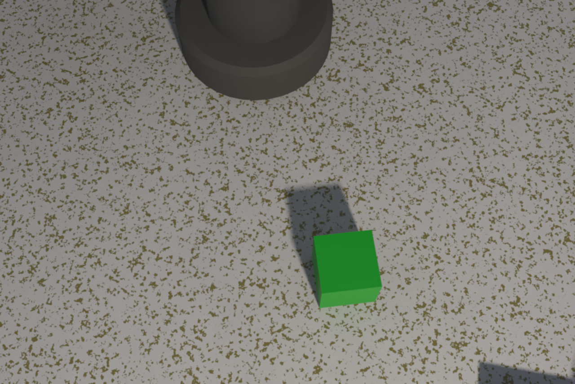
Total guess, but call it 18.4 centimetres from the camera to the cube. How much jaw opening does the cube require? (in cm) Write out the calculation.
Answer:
Depth ≈ 34.8 cm
Opposite edges: (314, 272), (378, 264)
Apparent span = √((378 - 314)² + (272 - 264)²) = 64 px
Focal length ≈ 650 px
True span = depth × apparent span / focal length = 34.8 × 64 / 650 = 3.4 cm
